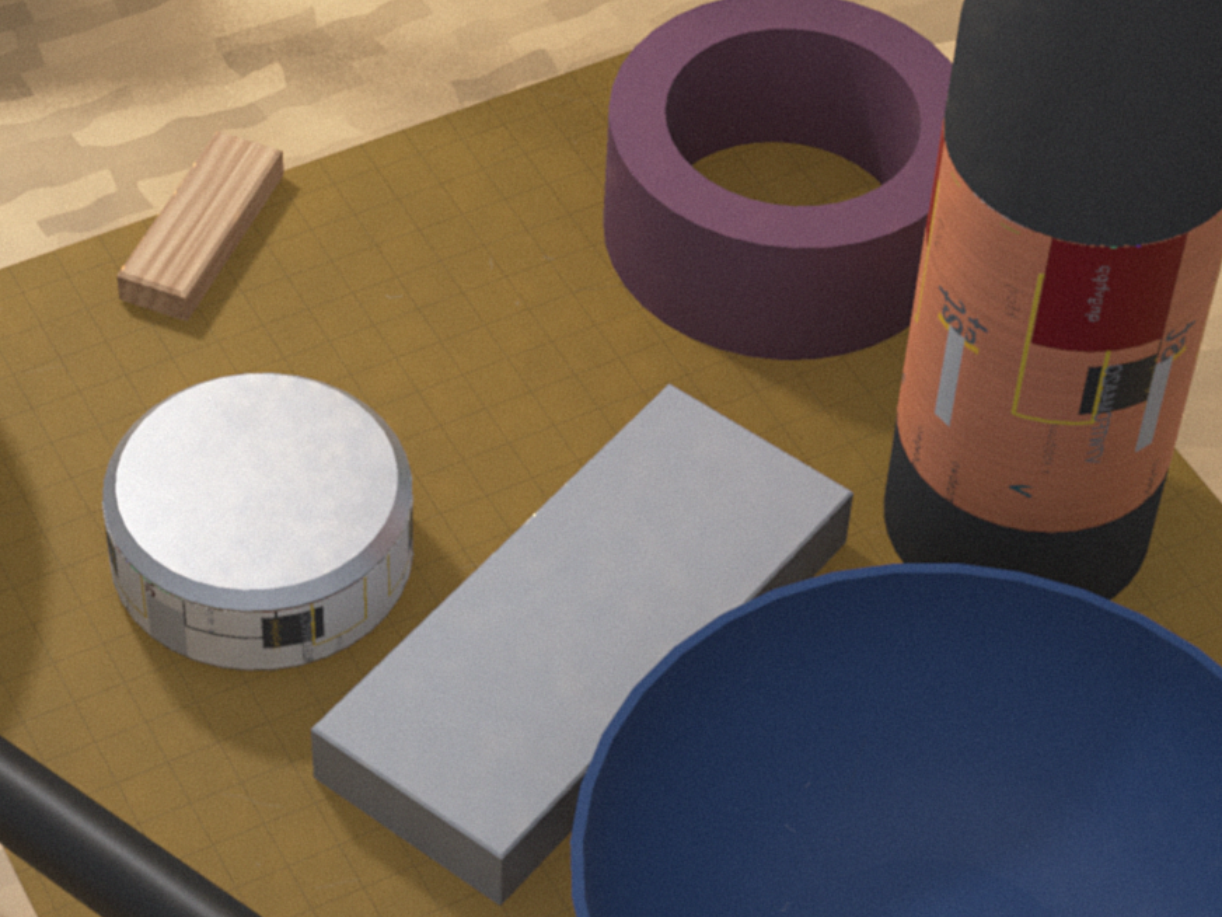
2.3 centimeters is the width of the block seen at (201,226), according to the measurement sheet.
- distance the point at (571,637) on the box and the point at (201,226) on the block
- 17.9 centimeters
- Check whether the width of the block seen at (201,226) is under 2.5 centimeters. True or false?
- true
